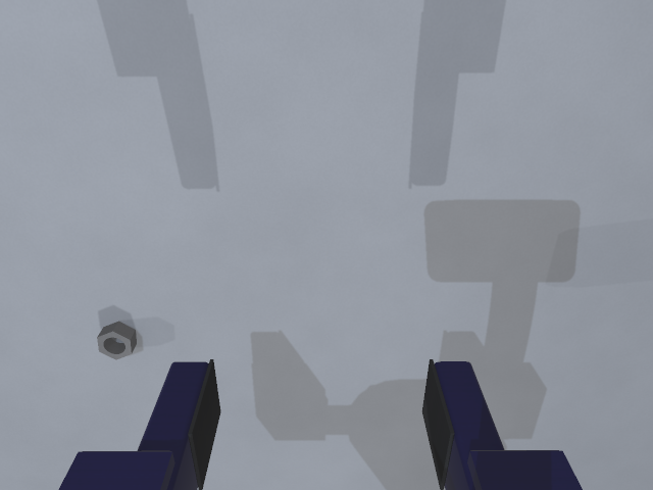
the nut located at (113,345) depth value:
19.7 cm.
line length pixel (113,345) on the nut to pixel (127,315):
1.5 cm.
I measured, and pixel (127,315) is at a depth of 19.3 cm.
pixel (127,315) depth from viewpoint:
19.3 cm.
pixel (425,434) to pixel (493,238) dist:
10.7 cm.
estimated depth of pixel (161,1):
14 cm.
